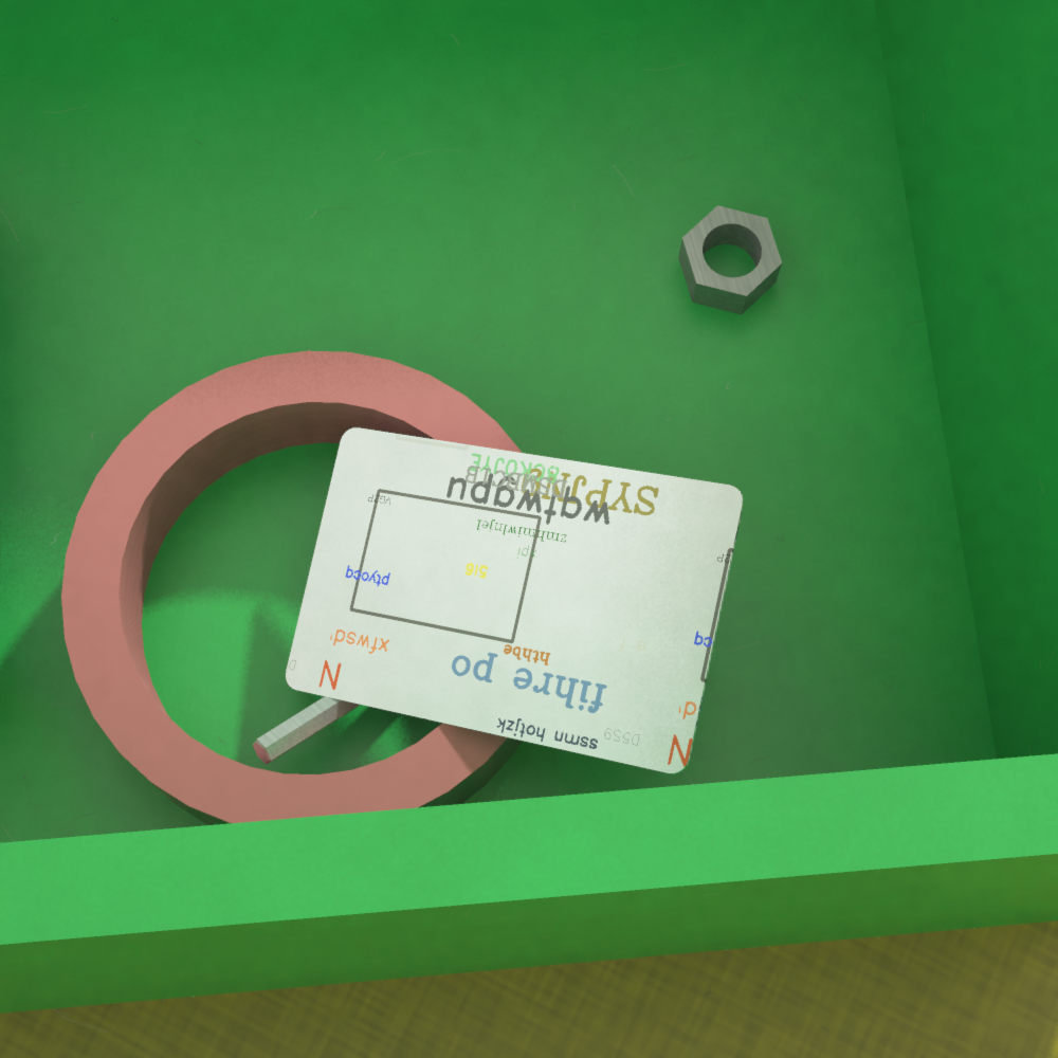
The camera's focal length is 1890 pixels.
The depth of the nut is 16 inches.
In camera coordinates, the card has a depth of 14 inches.
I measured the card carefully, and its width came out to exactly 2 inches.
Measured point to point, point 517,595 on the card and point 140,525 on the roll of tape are 3 inches apart.
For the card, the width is 2 inches.
